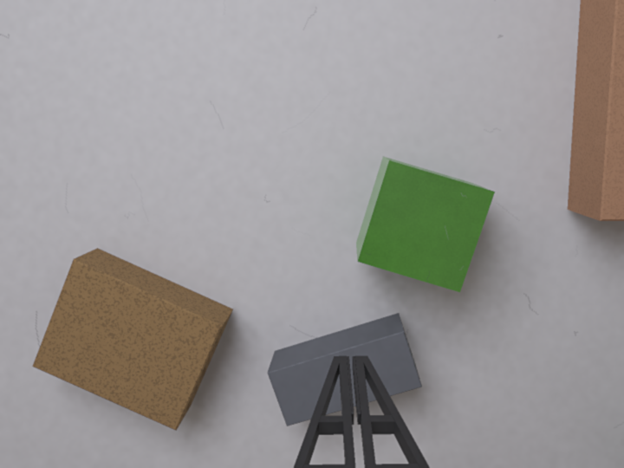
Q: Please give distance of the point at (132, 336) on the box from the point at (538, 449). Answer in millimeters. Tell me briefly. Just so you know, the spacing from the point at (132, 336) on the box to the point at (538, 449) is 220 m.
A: About 225 mm, going by the photo. Is 220 m a typo?
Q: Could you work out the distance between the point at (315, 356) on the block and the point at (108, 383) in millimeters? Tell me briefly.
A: Around 105 mm, point to point.
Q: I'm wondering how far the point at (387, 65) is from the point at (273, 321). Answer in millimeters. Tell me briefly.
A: Looks like 146 mm.
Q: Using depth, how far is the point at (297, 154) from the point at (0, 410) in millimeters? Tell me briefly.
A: 224 mm or so.
